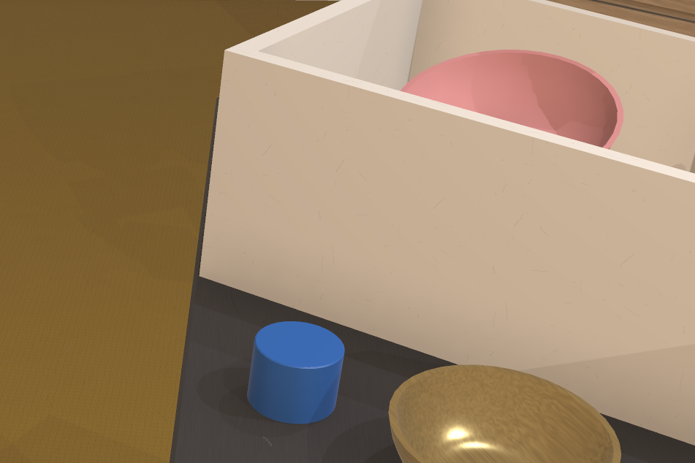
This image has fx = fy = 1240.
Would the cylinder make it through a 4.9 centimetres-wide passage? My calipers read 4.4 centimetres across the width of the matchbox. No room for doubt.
Yes
